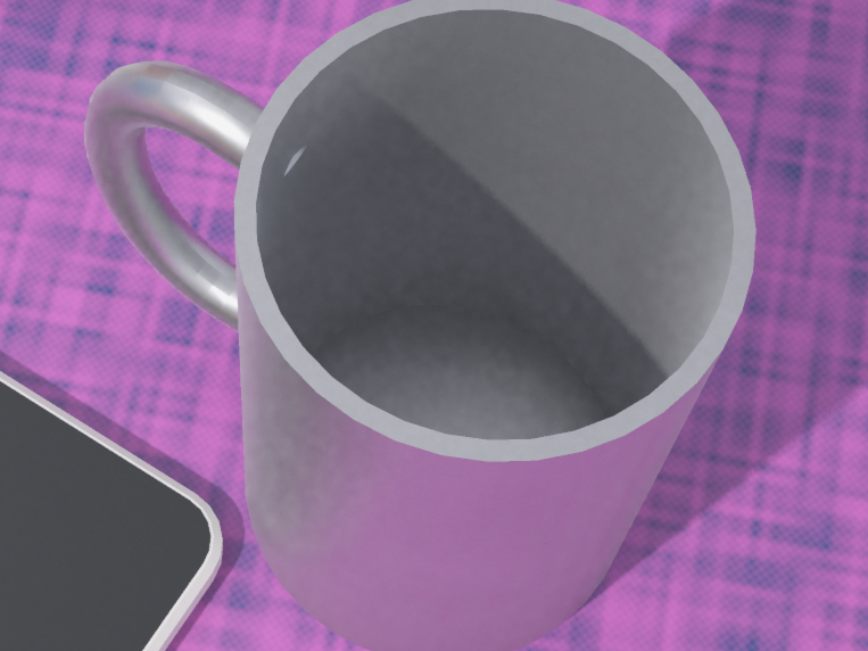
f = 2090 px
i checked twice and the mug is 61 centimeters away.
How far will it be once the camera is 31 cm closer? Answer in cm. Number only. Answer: 30
